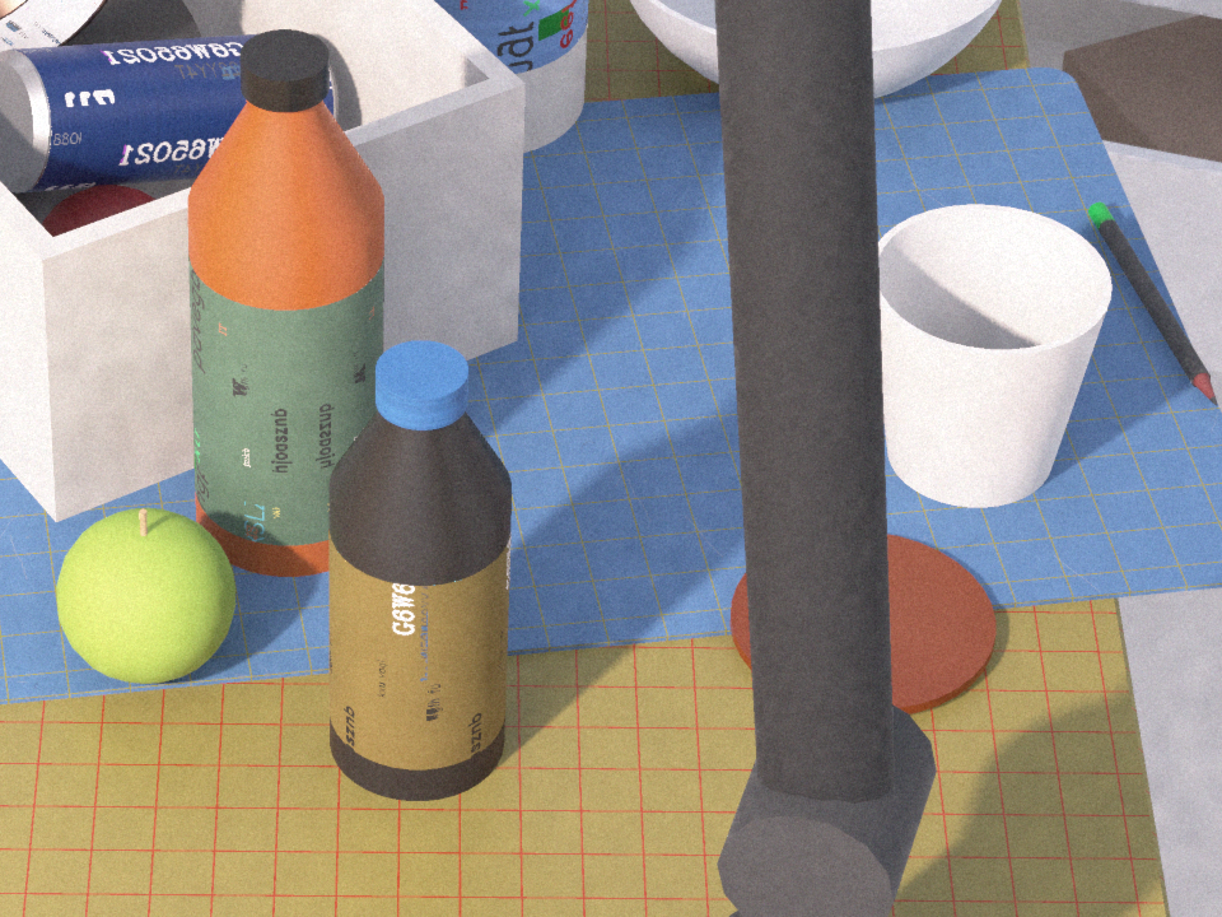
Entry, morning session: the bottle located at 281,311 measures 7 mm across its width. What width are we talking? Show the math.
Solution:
7 mm can't be right, so I'll go by the picture.
Depth: about 160.0 cm
Edge pixels: (190, 303), (383, 303)
Span in the image = 383 - 190 = 193 px
Focal length: about 4630 px
Real span = depth * span in the image / focal length = 160.0 * 193 / 4630 = 6.7 cm
